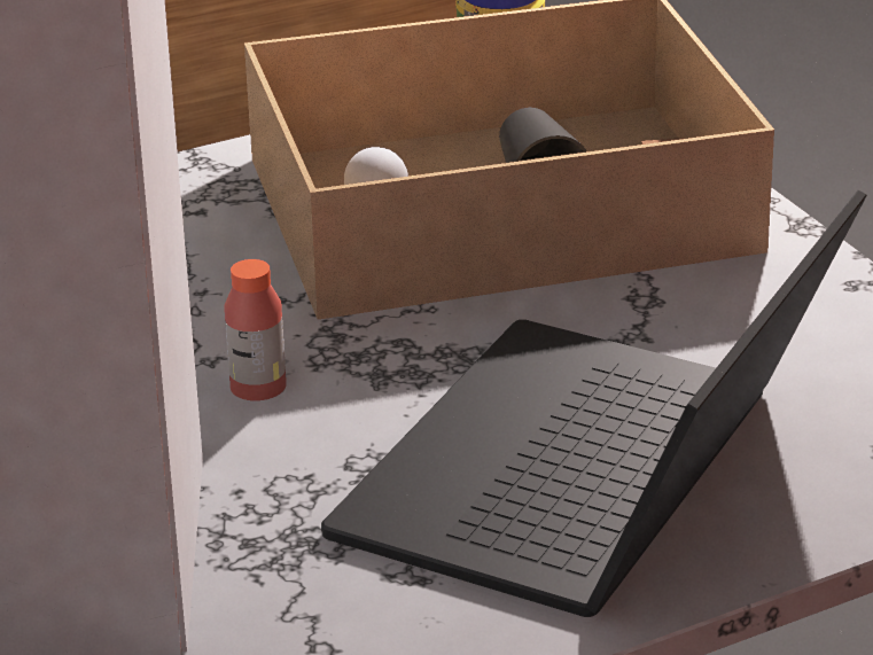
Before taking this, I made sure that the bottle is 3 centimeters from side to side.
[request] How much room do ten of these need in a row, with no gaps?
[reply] 30 centimeters
